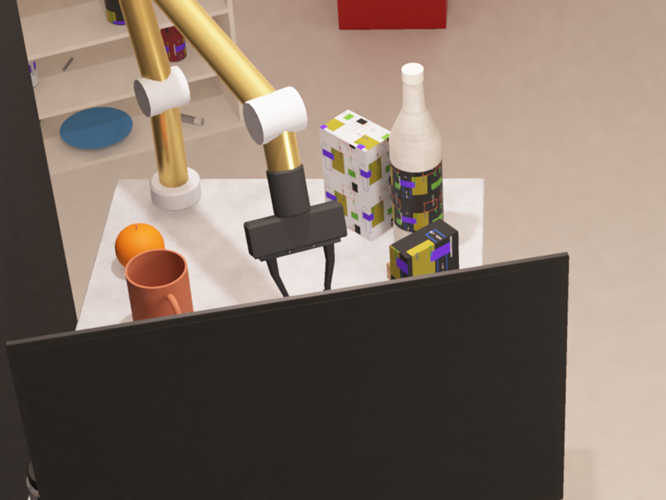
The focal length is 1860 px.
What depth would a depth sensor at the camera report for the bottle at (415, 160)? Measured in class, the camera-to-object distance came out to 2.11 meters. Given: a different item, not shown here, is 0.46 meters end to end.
2.11 meters

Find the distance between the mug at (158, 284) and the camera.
Around 2.12 meters

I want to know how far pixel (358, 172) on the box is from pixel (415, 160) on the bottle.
Around 0.09 meters

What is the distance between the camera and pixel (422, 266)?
Around 1.99 meters

